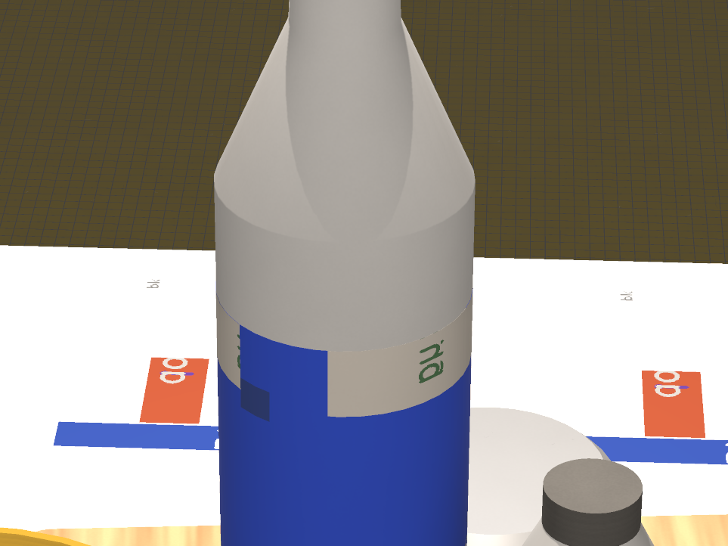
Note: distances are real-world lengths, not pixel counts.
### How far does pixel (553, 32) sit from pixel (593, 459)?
Close to 235.9 centimetres.

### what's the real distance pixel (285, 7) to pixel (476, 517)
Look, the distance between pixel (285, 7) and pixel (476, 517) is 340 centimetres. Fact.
I get 340 centimetres.

